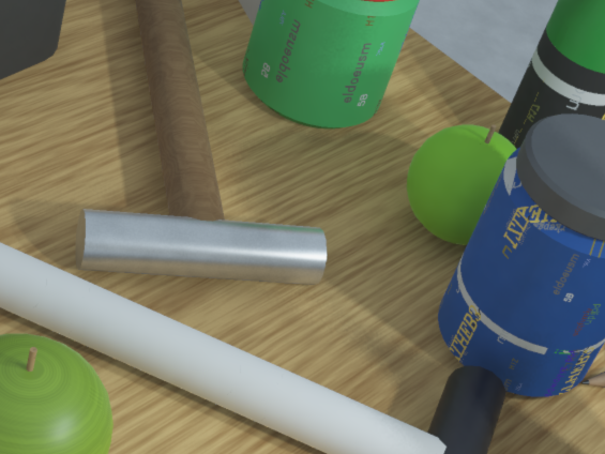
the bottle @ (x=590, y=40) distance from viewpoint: 0.709 metres
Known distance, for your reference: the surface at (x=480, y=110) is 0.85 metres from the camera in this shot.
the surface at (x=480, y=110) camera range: 0.85 metres
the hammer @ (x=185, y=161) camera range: 0.702 metres
